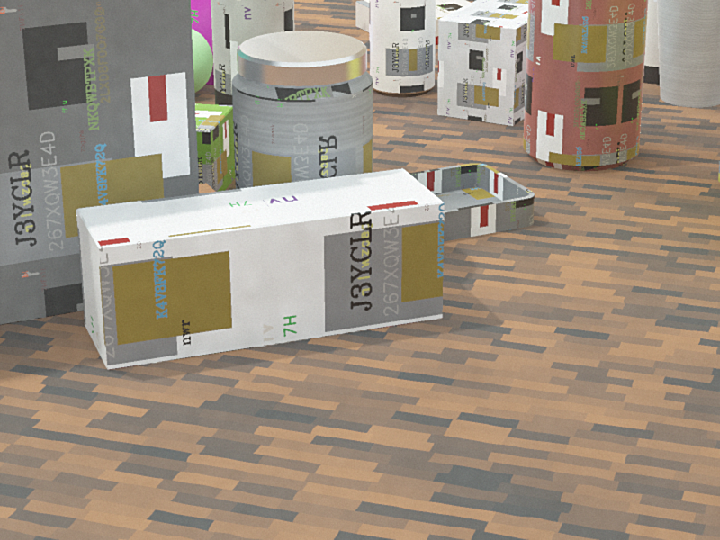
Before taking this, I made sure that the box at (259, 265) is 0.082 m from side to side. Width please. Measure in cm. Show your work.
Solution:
Actual size = 8.2 cm (given)
Answer: 8.2 cm
